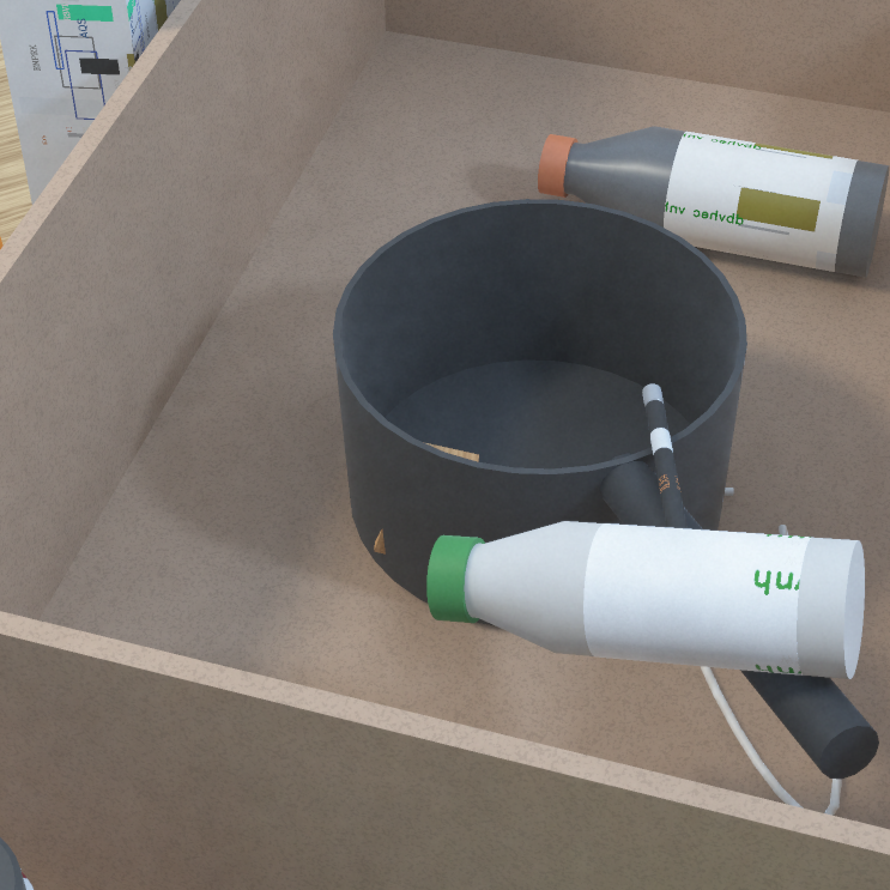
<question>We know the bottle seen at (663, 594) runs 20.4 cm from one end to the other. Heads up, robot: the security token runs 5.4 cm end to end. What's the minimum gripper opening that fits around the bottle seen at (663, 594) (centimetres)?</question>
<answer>6.2 cm</answer>
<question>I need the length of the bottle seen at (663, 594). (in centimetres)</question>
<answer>20.4 cm</answer>
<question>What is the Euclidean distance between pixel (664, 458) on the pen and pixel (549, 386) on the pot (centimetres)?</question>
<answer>25.5 cm</answer>
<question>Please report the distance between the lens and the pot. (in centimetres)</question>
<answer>135.2 cm</answer>
